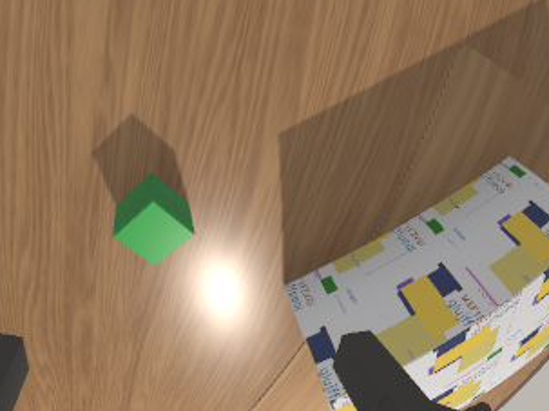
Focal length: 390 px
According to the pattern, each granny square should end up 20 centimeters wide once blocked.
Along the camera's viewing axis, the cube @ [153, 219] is 16.3 centimeters out.
